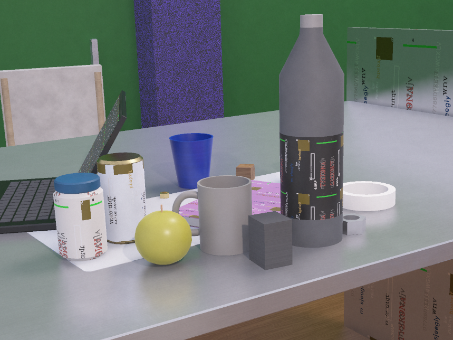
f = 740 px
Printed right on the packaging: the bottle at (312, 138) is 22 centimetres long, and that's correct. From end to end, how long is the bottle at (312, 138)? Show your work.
Physical span ≈ 22.0 cm (as stated)
So the length is 22.0 cm.
